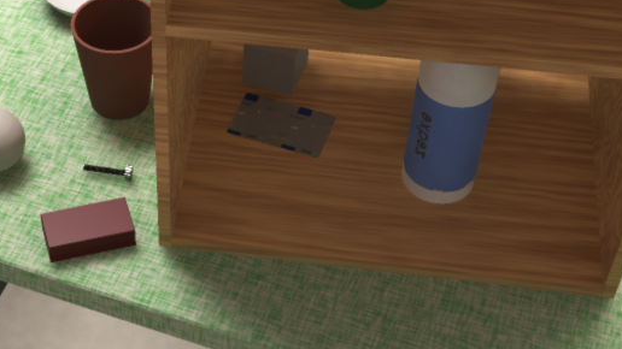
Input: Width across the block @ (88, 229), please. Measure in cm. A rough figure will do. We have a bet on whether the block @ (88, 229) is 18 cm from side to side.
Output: 4 cm
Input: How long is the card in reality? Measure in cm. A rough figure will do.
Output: 8 cm
